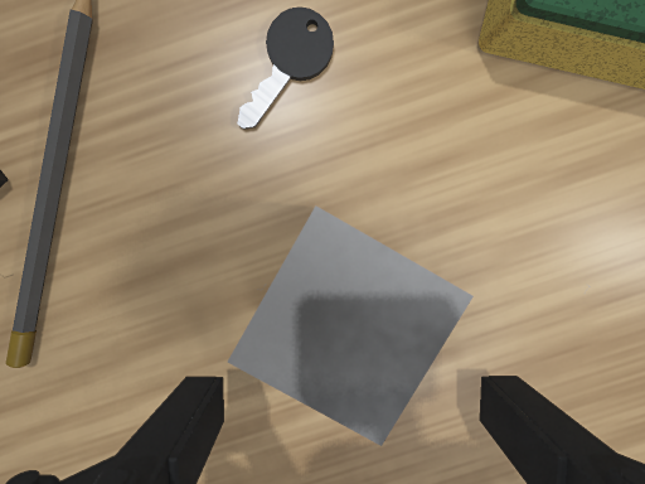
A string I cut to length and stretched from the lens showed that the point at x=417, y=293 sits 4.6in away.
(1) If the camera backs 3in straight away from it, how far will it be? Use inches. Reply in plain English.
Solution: Going by the figure you gave, it's 7.6in.
